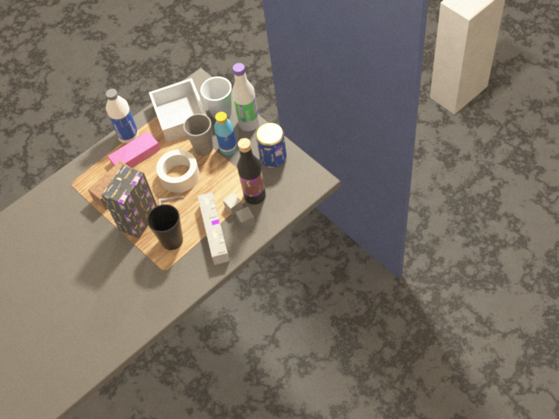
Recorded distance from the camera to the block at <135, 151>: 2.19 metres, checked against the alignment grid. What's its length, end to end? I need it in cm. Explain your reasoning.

Distance = 219.0 cm (as stated)
Endpoints: (113, 165), (155, 140)
Size in the image = √((155 − 113)² + (165 − 140)²) = 49 px
Focal length ≈ 790 px
Real size = distance × size in the image ÷ focal length = 219.0 × 49 ÷ 790 = 13.6 cm
